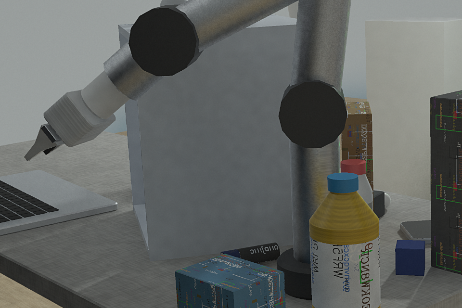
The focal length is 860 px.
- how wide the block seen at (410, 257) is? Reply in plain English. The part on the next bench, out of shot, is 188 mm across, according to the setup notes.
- I'd put it at 33 mm.
